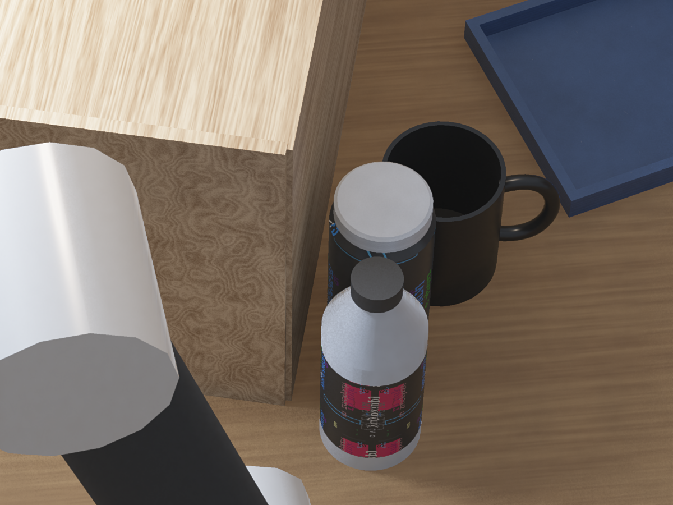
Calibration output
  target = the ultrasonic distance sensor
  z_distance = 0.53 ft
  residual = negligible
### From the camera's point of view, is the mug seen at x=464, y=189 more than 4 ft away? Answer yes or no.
yes

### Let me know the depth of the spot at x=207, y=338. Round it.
6 ft

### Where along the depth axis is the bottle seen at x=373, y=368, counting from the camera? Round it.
5 ft

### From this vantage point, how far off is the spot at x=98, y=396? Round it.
4 ft

